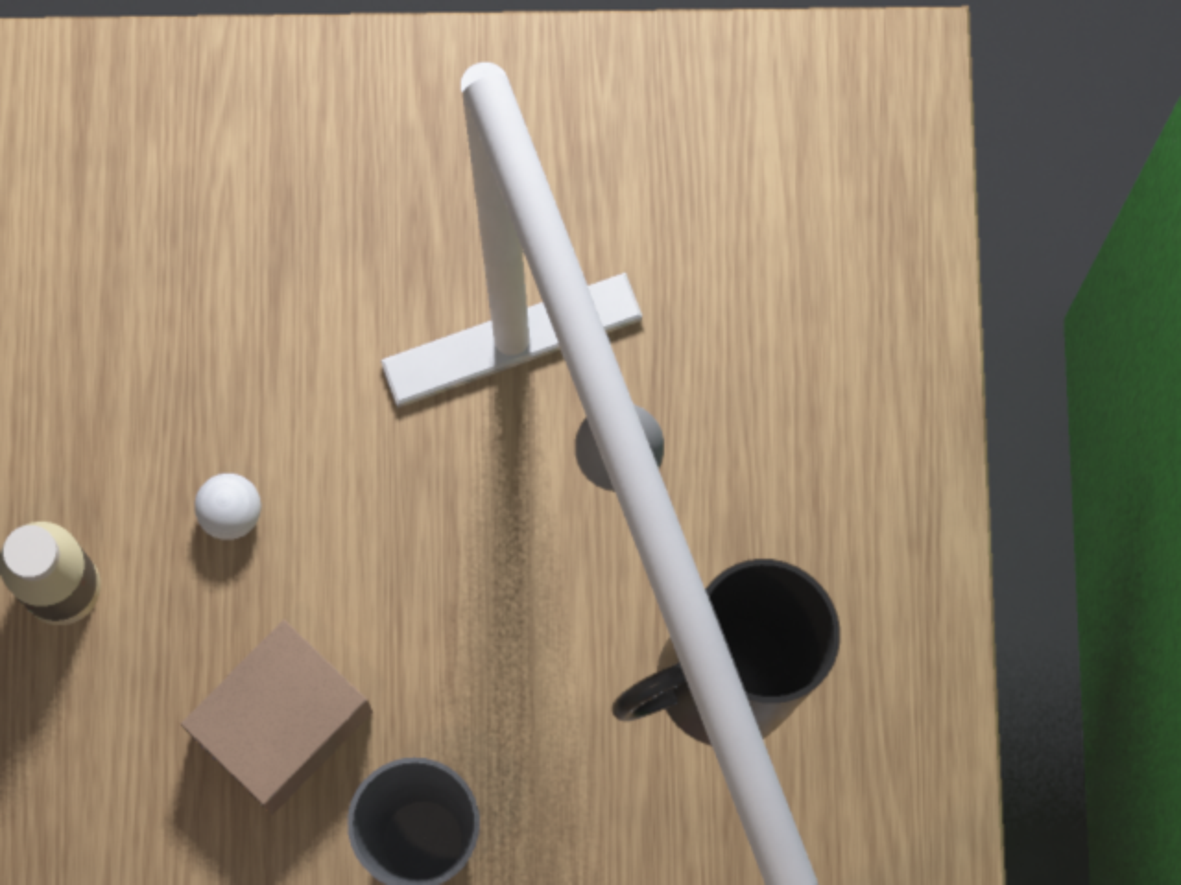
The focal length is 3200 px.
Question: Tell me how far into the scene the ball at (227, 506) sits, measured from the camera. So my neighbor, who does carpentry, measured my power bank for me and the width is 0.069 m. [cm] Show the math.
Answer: Real size ≈ 3.7 cm
Edge pixels: (205, 483), (250, 528)
Apparent size = √((250 − 205)² + (528 − 483)²) = 64 px
Distance from the camera = focal length × real size / apparent size = 3200 × 3.7 / 64 = 185.0 cm
